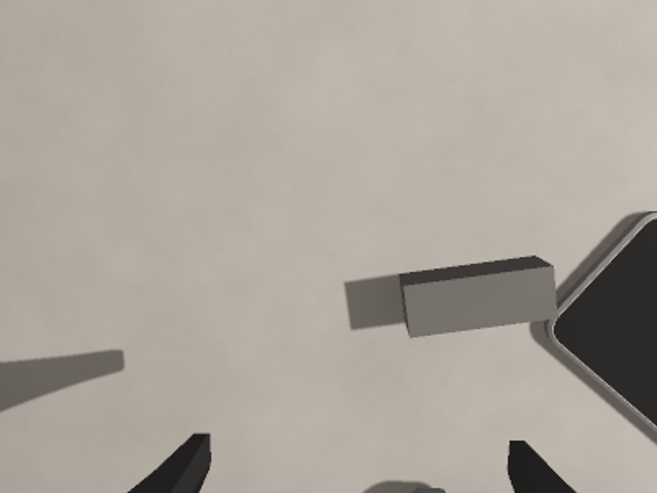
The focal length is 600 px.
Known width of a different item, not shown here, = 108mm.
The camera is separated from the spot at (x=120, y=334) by 261mm.
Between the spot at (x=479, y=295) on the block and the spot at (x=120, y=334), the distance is 152mm.
